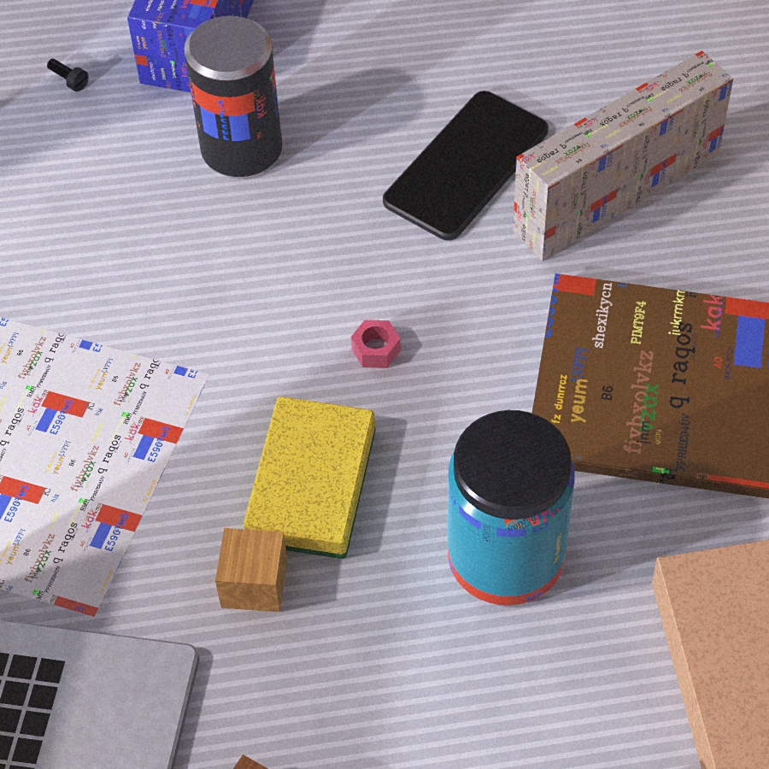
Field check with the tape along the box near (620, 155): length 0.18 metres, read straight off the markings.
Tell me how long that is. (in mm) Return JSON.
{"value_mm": 180}
